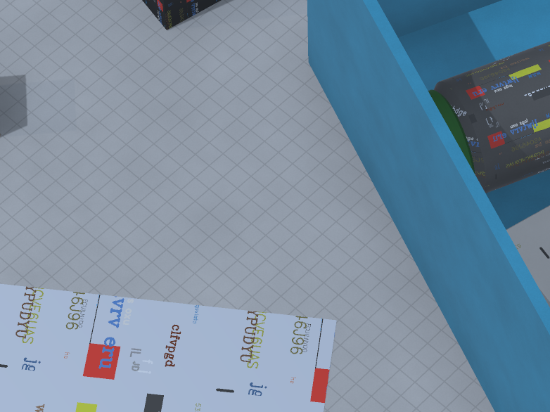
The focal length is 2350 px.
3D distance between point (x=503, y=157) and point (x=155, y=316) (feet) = 0.8
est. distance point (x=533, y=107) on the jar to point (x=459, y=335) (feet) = 0.5
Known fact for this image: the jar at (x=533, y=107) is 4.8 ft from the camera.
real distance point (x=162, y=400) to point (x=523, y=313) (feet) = 0.8
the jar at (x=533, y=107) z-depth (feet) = 4.8
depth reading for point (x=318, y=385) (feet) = 4.7
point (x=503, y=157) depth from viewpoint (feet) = 4.8
